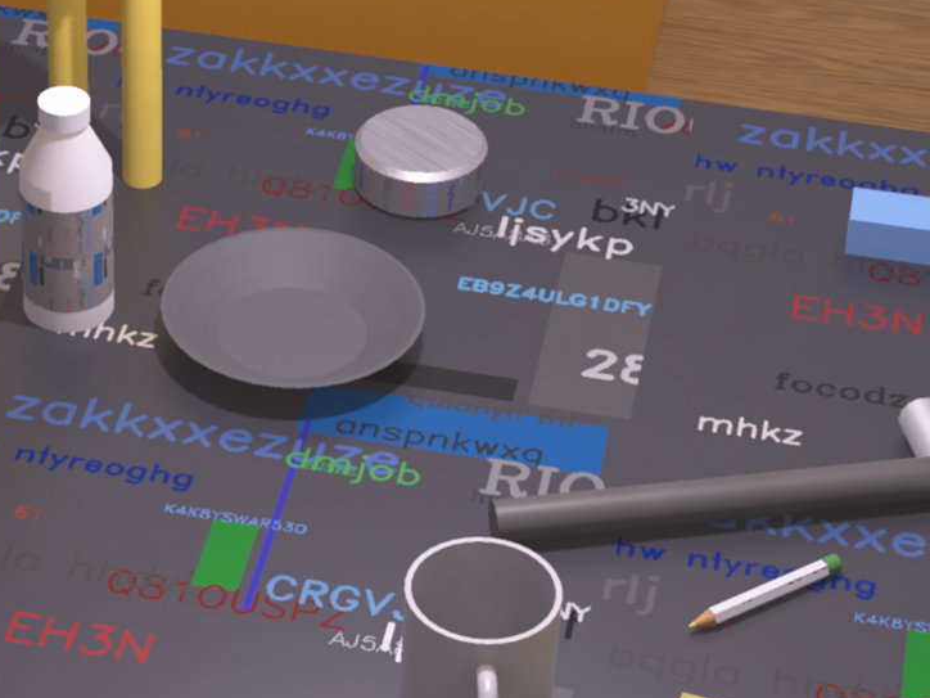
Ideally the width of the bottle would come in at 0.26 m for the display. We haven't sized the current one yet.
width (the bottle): 0.05 m.
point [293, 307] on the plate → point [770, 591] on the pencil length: 0.37 m.
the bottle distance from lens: 1.93 m.
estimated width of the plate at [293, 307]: 0.16 m.
